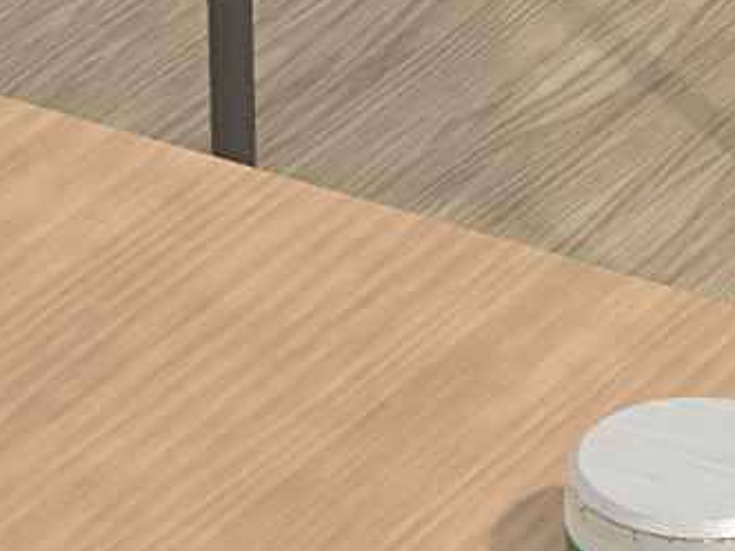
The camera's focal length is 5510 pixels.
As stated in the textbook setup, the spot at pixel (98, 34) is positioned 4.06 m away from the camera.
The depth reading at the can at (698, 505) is 1.73 m.
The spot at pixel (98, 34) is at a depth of 4.06 m.
